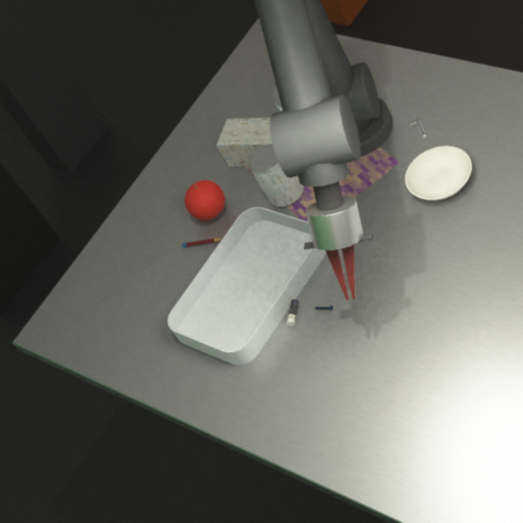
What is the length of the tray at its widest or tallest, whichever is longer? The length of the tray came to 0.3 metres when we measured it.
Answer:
0.3 metres
